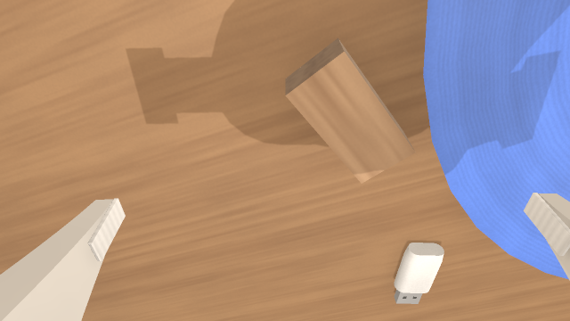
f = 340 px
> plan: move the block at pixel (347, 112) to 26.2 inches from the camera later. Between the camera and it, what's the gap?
approx. 4.4 inches
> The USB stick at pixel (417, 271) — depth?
approx. 6.5 inches
